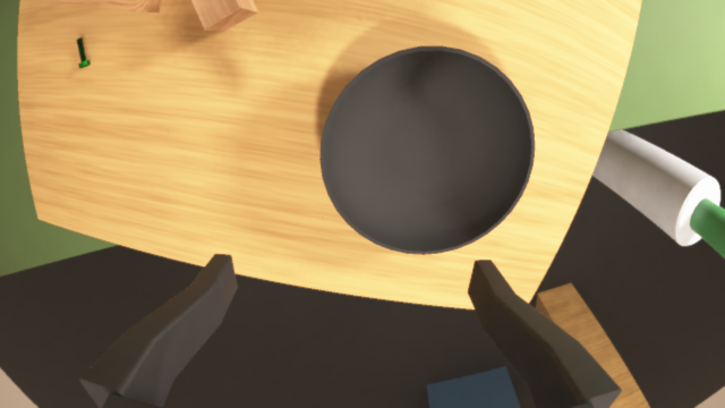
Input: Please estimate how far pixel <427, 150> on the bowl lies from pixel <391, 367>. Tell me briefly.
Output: Straight-line distance, pixel <427, 150> on the bowl to pixel <391, 367>: 1.431 metres.
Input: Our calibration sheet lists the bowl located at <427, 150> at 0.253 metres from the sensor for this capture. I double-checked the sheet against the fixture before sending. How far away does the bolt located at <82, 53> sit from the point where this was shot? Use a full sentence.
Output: The bolt located at <82, 53> is at a depth of 0.205 metres.
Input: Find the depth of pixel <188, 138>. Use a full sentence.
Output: Relative to the camera, pixel <188, 138> sits at a depth of 0.251 metres.
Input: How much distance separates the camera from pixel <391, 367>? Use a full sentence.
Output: Pixel <391, 367> has a depth from the camera of 1.446 metres.
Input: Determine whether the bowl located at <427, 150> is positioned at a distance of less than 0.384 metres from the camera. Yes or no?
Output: yes
